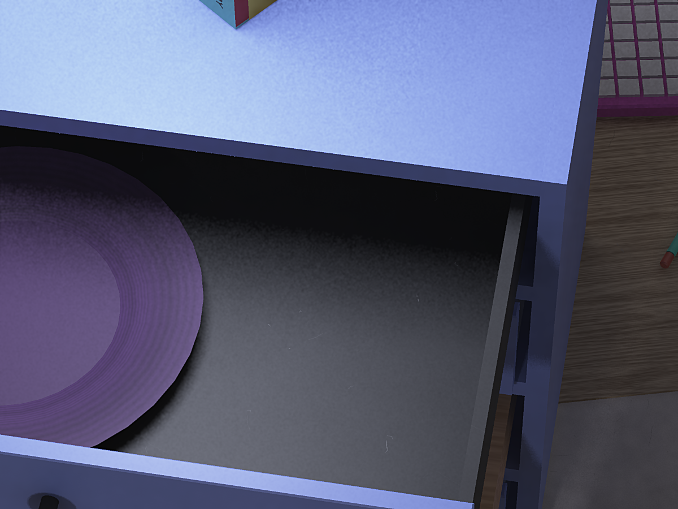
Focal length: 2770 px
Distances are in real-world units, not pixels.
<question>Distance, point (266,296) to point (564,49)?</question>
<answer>0.23 meters.</answer>
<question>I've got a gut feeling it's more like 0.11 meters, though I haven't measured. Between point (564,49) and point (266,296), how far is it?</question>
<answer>0.23 meters.</answer>
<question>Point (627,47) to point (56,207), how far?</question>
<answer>0.65 meters.</answer>
